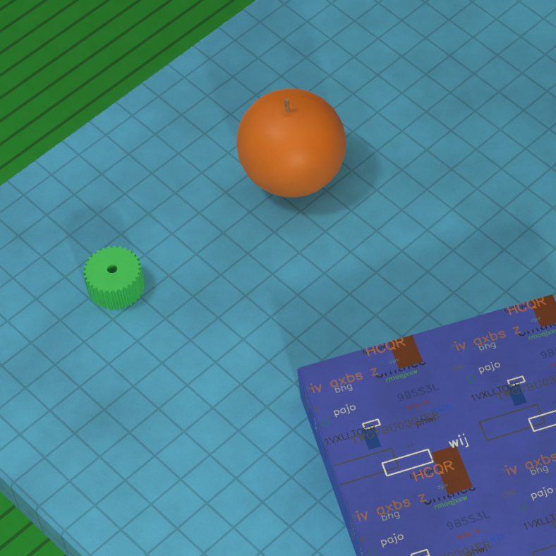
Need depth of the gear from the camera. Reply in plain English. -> 1195 millimeters.
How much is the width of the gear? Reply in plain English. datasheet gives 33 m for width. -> That 33 m doesn't fit this picture. I'd estimate 33 millimeters.
